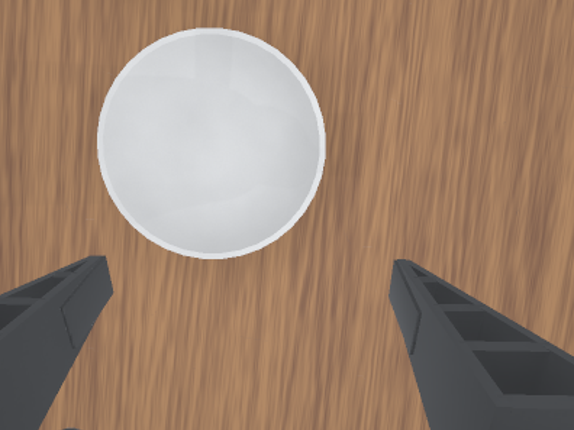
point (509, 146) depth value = 216 millimeters
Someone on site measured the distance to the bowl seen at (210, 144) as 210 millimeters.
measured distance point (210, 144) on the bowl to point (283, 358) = 130 millimeters
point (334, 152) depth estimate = 214 millimeters
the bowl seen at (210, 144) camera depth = 210 millimeters
